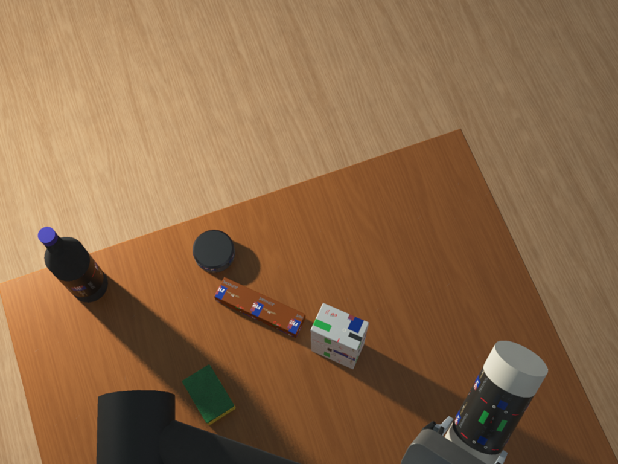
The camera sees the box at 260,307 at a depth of 172.1 cm.
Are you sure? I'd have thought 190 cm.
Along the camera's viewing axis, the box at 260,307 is 172.1 cm out.
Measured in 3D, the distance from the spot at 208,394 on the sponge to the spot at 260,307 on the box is 19.9 cm.
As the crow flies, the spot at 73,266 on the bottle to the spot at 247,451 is 63.2 cm.
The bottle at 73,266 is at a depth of 158.2 cm.
